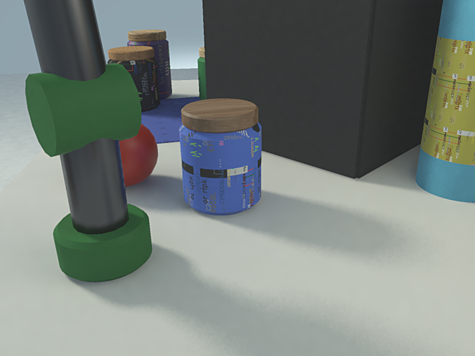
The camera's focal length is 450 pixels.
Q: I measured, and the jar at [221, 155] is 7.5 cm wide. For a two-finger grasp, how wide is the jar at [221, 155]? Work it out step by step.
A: Actual span ≈ 7.5 cm, as given
Answer: 7.5 cm
